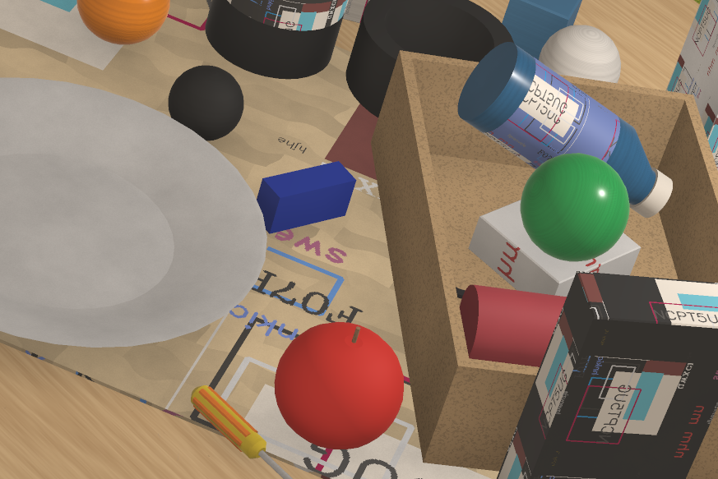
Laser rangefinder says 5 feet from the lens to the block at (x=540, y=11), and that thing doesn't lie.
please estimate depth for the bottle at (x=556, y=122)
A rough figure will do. ~4 feet
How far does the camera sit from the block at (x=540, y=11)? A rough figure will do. 5 feet
